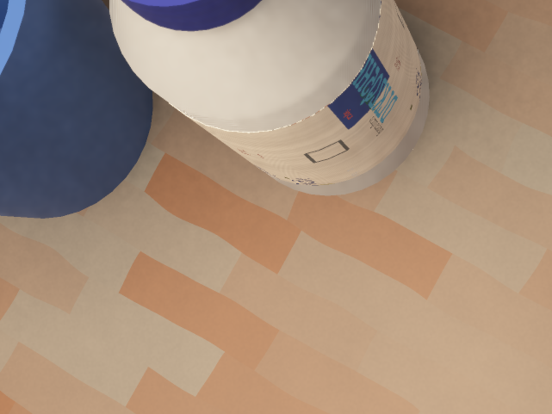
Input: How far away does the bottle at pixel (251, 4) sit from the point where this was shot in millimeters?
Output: Roughly 203 mm.
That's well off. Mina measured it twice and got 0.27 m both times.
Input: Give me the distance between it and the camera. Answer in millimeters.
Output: 270 mm.
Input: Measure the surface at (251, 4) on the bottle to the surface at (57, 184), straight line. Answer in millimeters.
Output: Roughly 130 mm.
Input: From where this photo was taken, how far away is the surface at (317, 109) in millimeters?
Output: Roughly 315 mm.
